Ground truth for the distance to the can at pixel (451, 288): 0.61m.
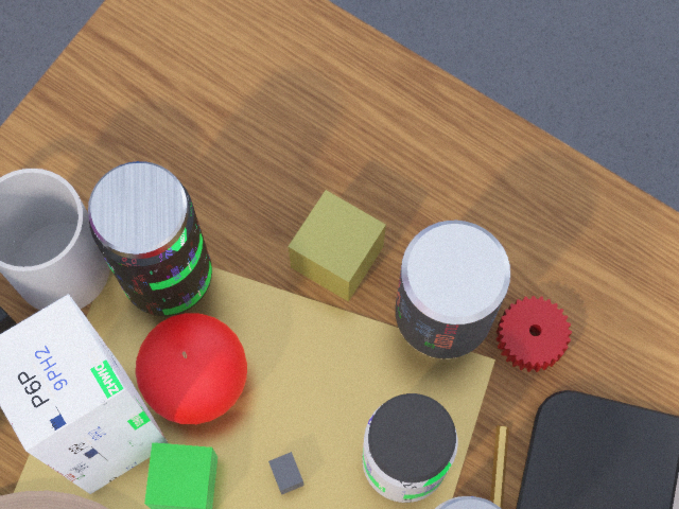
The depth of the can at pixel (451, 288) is 0.61m.
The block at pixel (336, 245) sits 0.662m from the camera.
